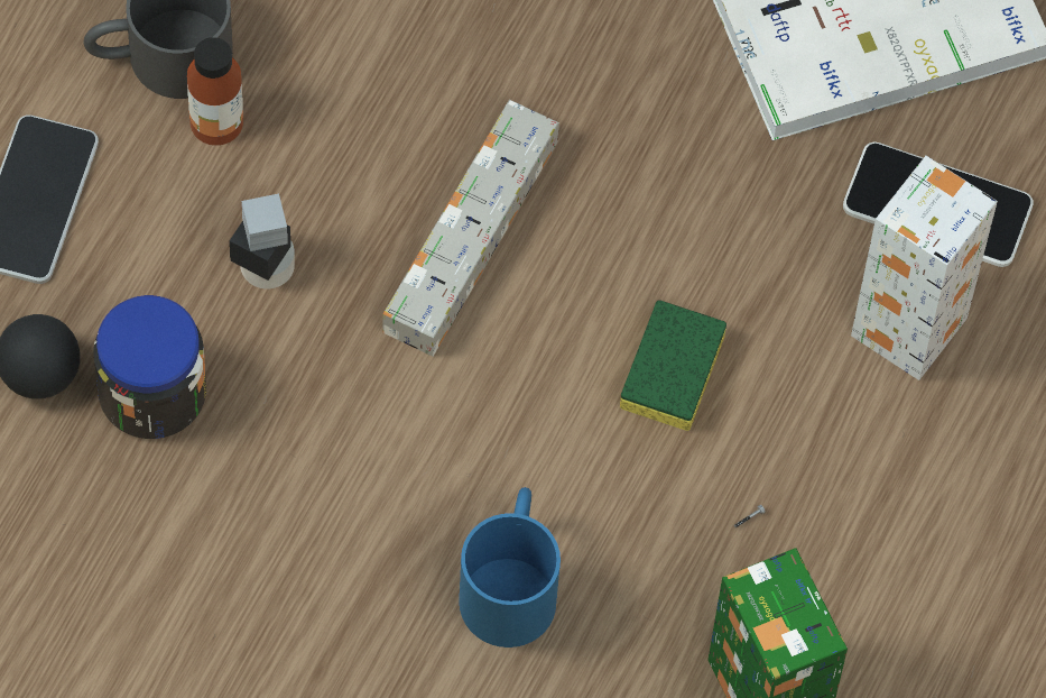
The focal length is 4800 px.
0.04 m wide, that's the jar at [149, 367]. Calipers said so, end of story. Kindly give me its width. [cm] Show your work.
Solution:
Real span = 4.0 cm (your figure)
So the width is 4.0 cm.
